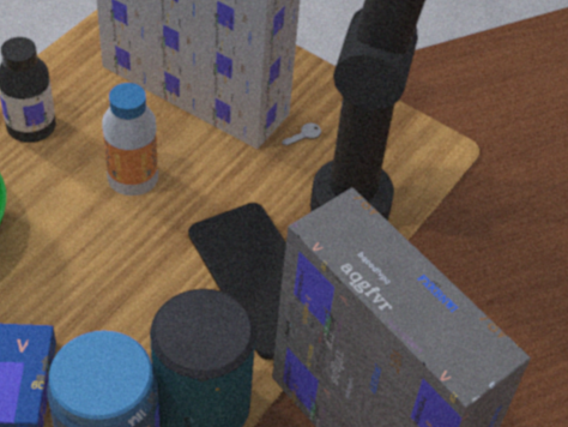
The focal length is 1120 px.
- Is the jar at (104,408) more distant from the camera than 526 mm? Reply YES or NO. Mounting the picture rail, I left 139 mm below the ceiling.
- YES.
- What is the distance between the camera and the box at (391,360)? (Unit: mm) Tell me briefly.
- Roughly 705 mm.
